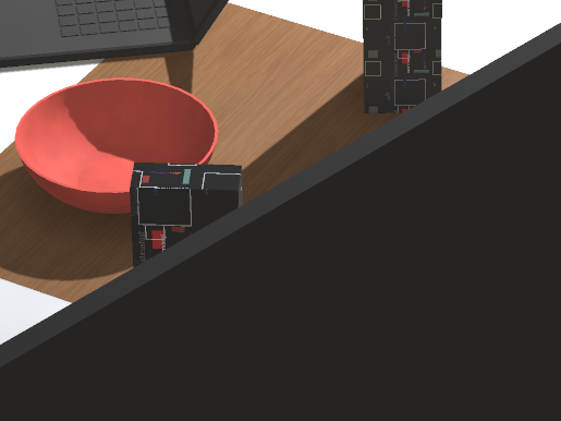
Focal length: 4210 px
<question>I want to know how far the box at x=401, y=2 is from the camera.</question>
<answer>The depth is 3.93 metres.</answer>
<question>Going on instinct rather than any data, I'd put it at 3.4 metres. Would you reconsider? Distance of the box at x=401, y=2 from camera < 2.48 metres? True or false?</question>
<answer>false</answer>
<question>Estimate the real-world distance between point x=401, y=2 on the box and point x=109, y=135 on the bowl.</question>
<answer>0.3 metres or so.</answer>
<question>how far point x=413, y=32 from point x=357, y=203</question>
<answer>Looks like 0.76 metres.</answer>
